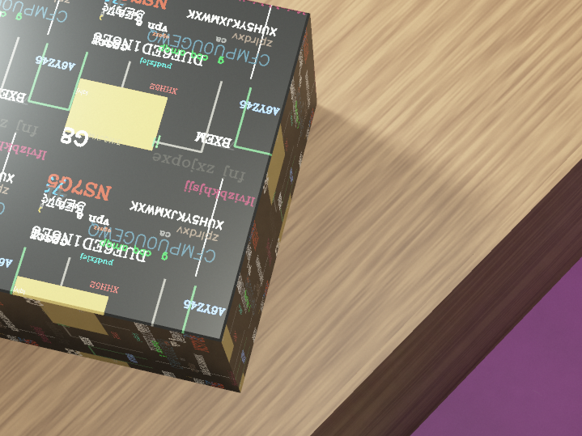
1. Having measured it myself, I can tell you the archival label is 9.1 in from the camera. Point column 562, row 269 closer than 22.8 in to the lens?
No.
